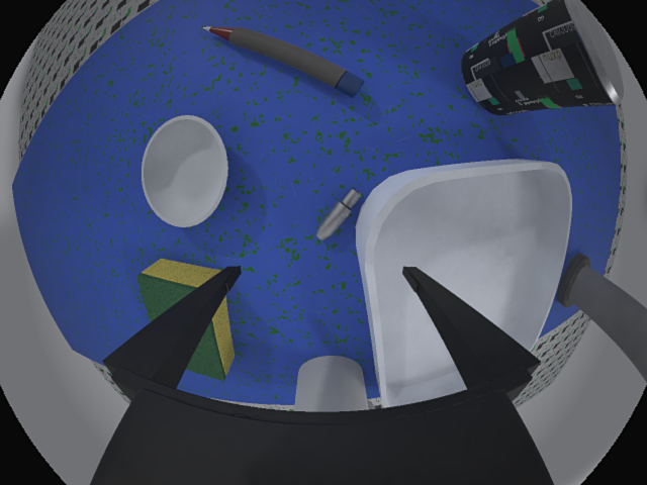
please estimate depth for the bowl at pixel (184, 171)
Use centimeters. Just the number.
14.4
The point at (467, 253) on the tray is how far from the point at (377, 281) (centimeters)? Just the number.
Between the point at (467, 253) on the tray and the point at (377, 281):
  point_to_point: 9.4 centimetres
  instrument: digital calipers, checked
9.4
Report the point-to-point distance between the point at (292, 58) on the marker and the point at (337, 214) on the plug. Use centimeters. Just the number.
12.3
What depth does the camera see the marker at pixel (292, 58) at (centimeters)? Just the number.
11.7
